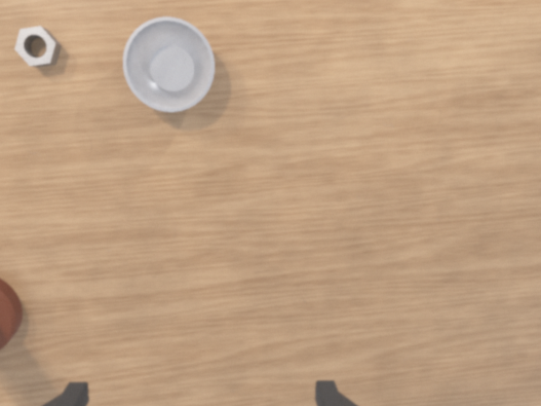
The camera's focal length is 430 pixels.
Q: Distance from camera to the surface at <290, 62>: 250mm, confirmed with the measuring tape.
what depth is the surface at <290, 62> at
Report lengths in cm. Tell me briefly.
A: That's 25 centimetres.
